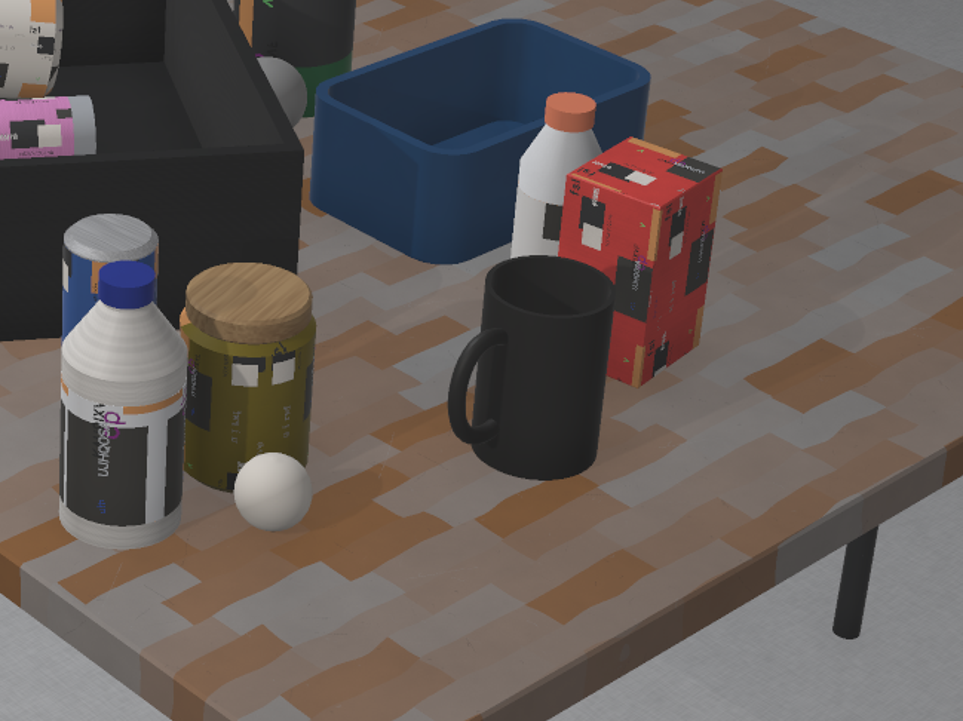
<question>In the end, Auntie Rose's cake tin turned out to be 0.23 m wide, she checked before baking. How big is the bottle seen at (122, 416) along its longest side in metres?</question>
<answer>That's around 0.16 m.</answer>
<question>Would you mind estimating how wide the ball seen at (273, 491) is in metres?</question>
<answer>Roughly 0.04 m.</answer>
